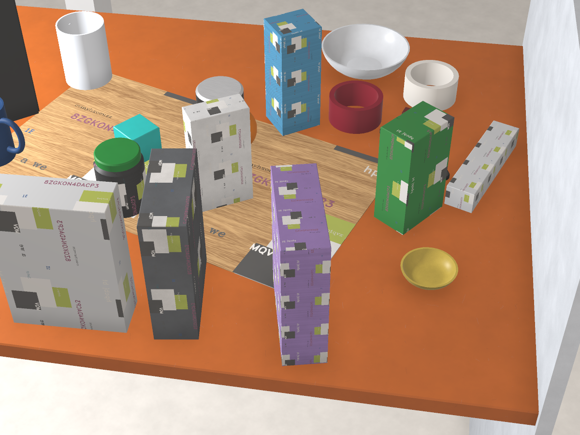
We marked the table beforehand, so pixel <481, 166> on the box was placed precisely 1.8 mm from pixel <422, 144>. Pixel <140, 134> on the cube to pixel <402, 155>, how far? 448 mm
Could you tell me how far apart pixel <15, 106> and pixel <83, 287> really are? 534 mm
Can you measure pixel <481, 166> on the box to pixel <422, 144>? That 1.8 mm doesn't fit this picture. I'd estimate 197 mm.
